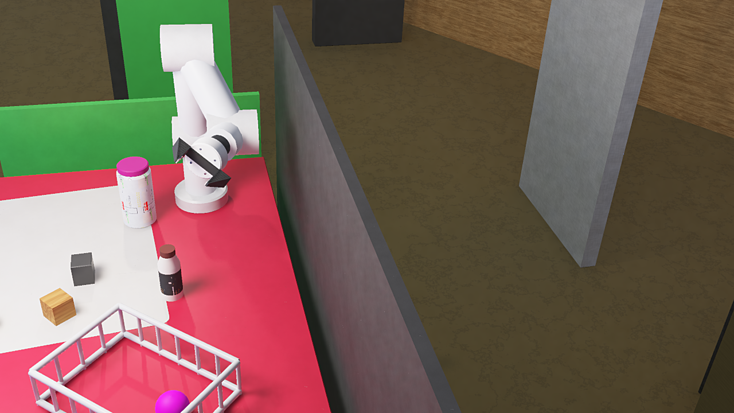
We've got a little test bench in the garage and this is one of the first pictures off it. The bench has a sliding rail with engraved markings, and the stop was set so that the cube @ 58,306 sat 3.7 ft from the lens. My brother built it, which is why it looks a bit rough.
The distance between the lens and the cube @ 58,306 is 3.7 ft.
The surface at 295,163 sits 4.4 ft from the camera.
